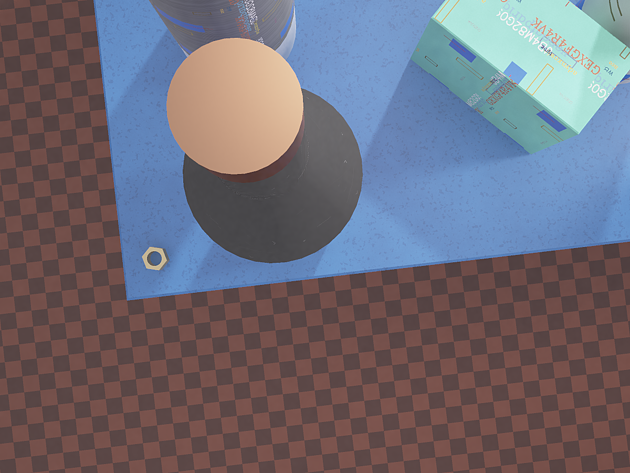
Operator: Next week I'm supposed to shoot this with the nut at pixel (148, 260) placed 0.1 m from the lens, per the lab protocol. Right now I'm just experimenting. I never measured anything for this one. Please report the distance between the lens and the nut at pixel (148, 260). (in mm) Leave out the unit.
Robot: 419
